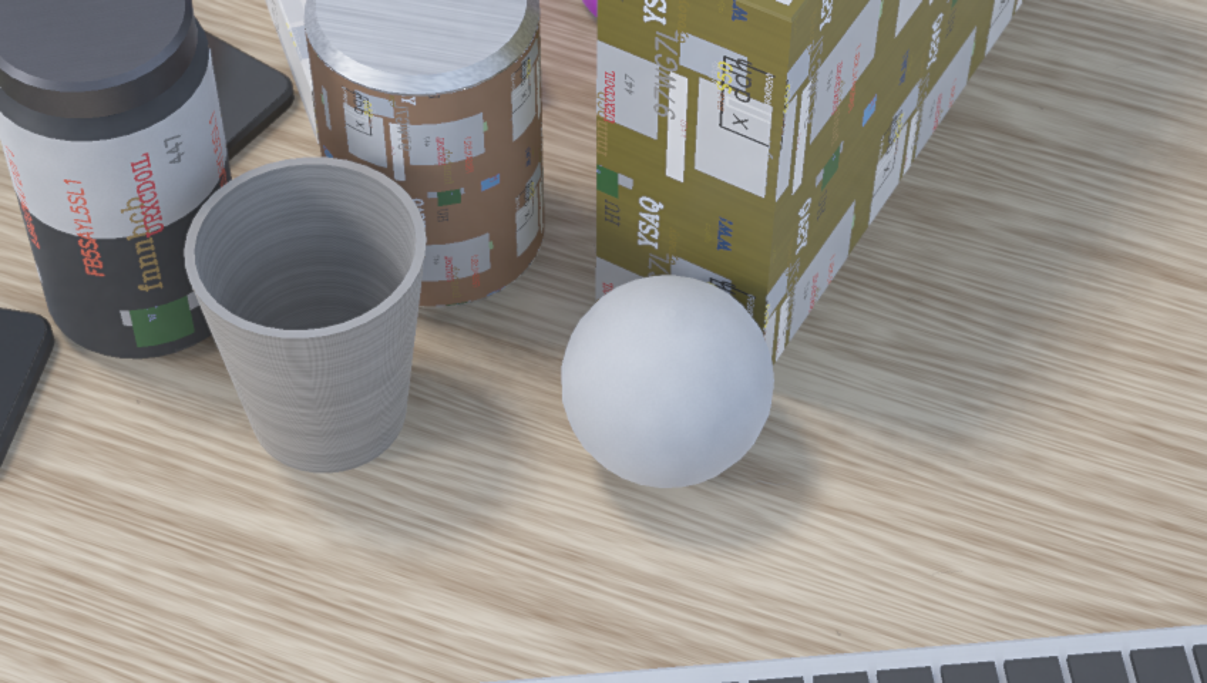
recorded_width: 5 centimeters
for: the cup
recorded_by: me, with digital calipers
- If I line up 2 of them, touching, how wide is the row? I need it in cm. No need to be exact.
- It works out to 10 centimeters.
